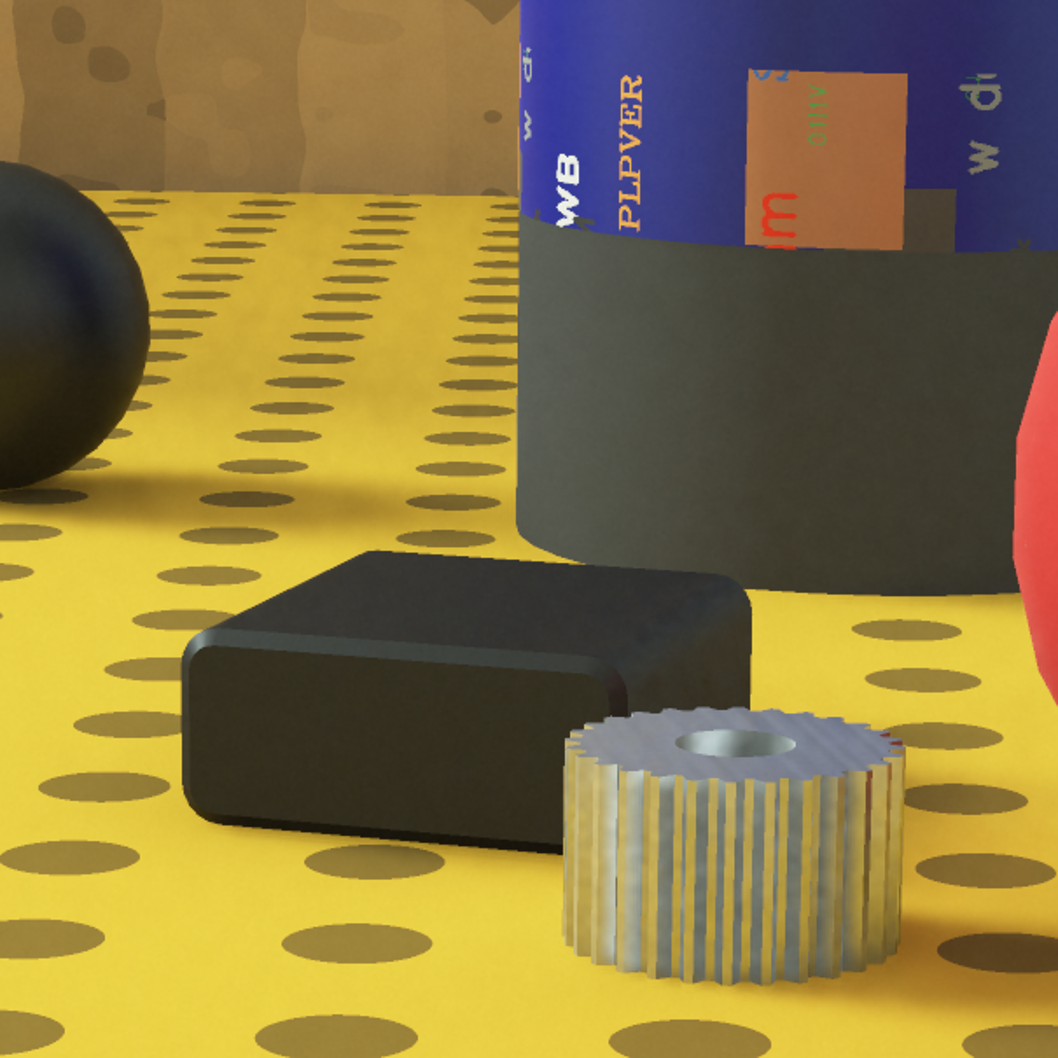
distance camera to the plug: 15 in
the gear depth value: 14 in
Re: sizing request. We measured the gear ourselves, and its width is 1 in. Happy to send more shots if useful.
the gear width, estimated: 1 in
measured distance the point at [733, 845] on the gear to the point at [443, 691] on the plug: 2 in
